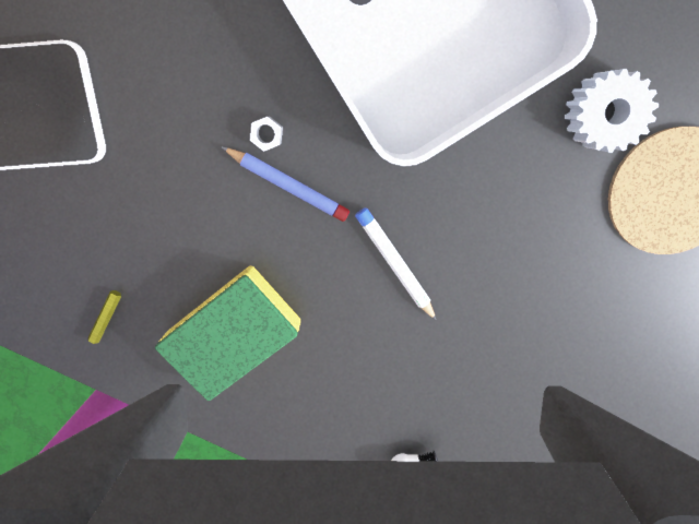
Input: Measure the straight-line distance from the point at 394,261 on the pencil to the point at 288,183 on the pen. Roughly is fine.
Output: 4in
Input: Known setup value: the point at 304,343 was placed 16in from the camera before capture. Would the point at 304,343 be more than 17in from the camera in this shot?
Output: no
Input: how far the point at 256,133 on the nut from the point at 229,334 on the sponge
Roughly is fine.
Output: 6in
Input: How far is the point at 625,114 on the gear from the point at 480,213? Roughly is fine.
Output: 4in
